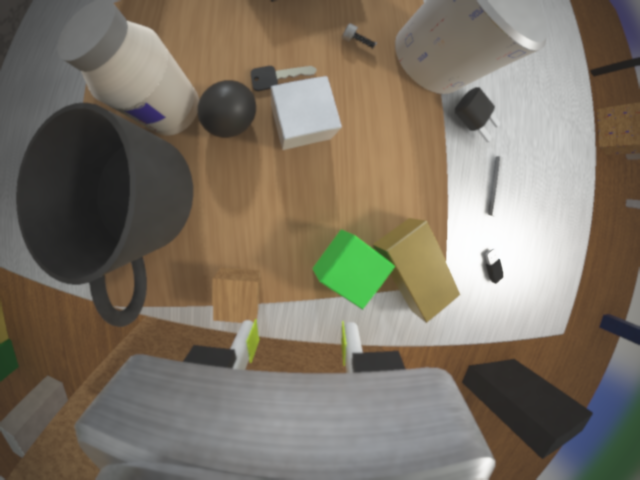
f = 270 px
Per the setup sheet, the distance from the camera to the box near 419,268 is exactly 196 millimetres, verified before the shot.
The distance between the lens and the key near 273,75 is 182 millimetres.
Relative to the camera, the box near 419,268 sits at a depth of 196 millimetres.
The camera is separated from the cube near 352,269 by 178 millimetres.
